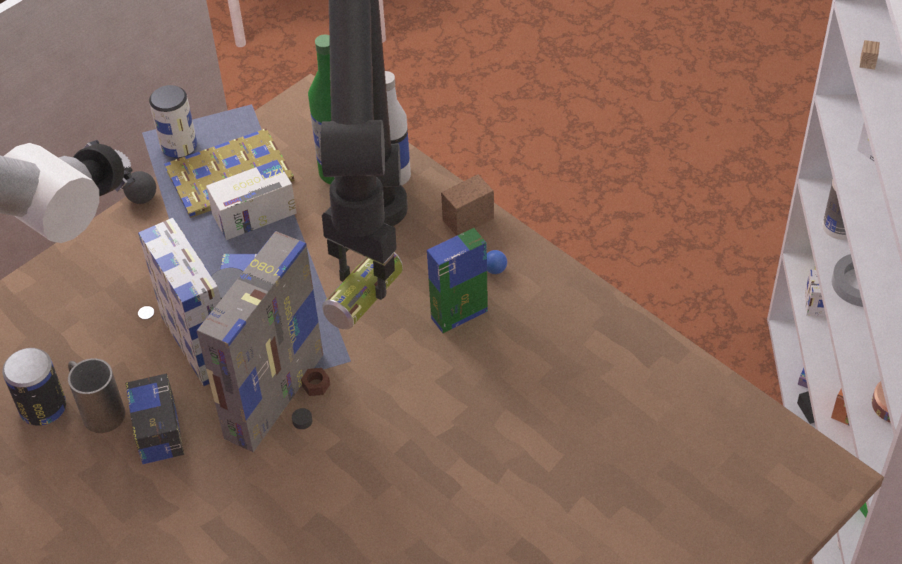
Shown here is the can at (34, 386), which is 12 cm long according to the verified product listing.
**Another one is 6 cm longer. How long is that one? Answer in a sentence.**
It works out to 18 cm.

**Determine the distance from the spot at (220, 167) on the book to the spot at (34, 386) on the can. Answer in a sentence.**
It comes to 56 cm.

